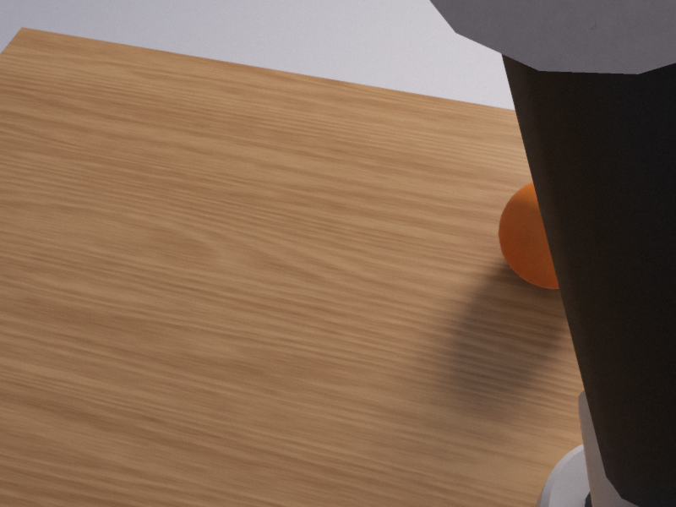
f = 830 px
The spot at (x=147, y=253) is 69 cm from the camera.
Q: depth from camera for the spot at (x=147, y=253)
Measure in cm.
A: 69 cm.
